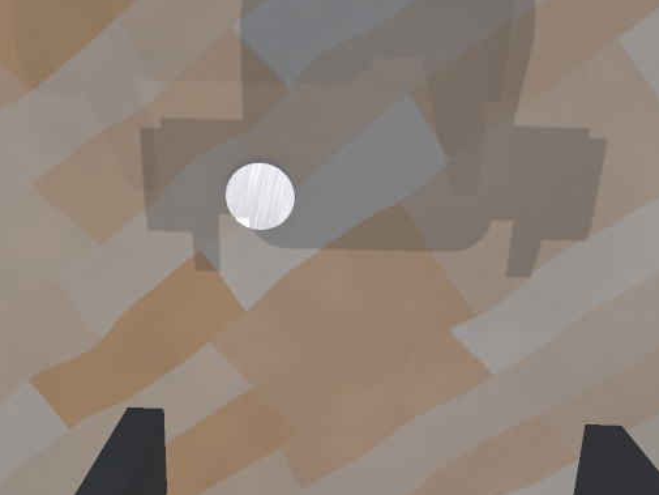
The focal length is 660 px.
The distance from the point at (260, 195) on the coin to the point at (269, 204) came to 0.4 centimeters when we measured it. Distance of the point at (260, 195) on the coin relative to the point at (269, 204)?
0.4 centimeters

